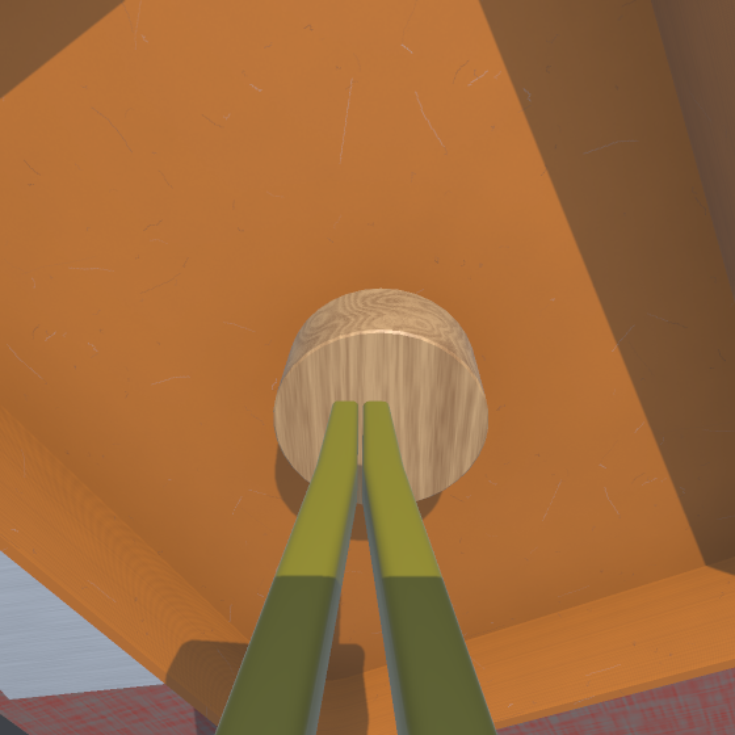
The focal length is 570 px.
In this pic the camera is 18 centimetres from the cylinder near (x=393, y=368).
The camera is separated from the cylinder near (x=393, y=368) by 18 centimetres.
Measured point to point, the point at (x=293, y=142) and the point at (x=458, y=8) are 6.1 centimetres apart.
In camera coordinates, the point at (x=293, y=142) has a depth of 18 centimetres.
